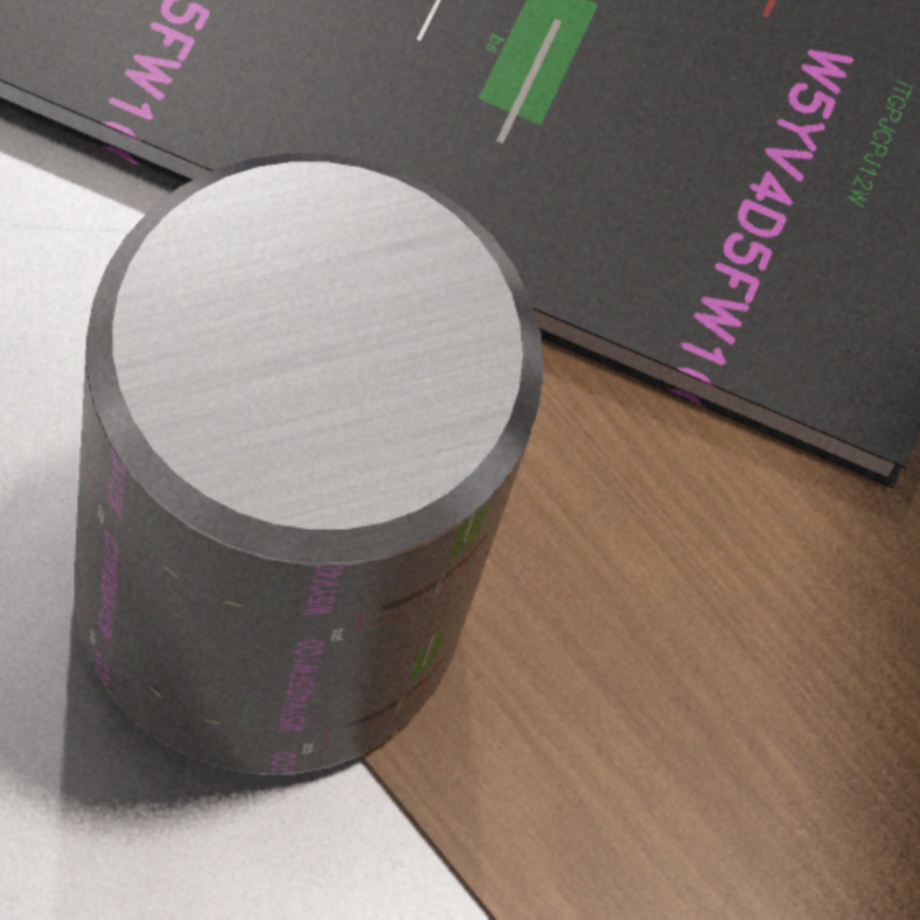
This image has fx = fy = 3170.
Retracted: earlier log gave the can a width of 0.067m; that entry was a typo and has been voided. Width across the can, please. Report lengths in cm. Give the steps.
Depth ~ 51.4 cm
Opposite edges: (82, 393), (495, 531)
Size in the image = sqrt((495 - 82)**2 + (531 - 393)**2) = 435 px
Actual size = depth * size in the image / focal length = 51.4 * 435 / 3170 = 7.1 cm
